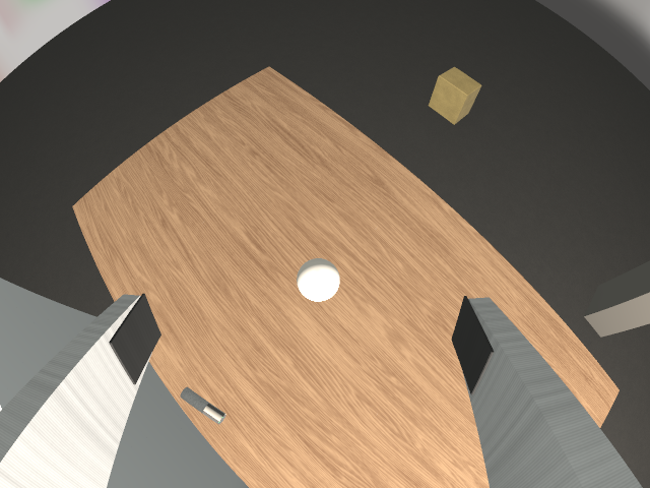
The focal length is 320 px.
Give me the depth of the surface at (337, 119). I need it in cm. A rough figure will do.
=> Approx. 57 centimetres.
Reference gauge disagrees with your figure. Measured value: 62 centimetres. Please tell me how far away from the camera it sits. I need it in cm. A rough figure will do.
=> 62 centimetres.
